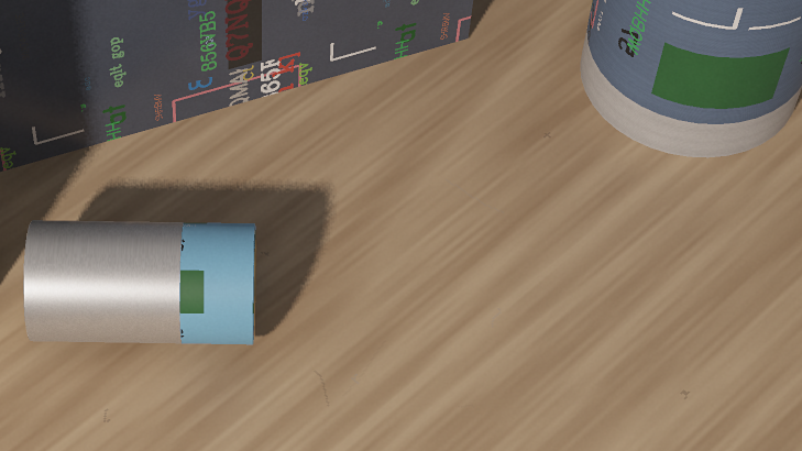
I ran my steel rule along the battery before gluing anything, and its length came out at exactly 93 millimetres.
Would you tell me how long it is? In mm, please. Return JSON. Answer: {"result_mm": 93}
